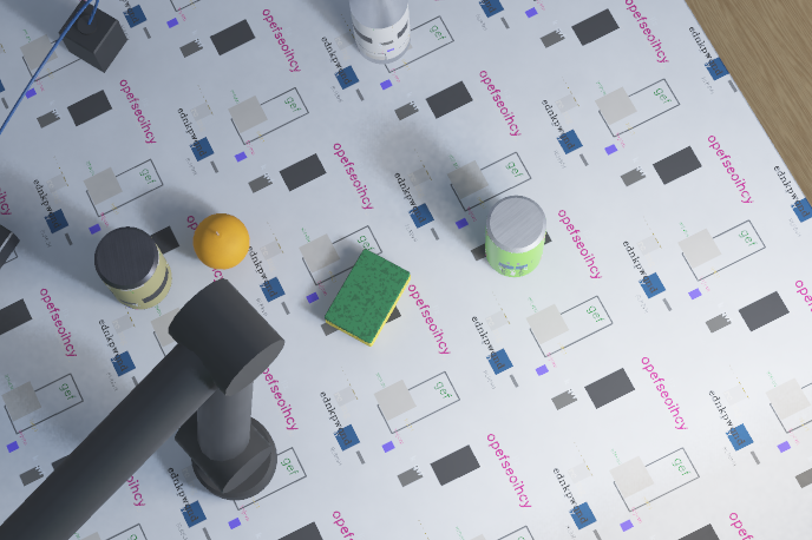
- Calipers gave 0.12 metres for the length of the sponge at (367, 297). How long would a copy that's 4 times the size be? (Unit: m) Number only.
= 0.48
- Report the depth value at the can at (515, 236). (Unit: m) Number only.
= 2.53
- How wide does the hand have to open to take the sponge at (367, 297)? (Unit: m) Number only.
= 0.08
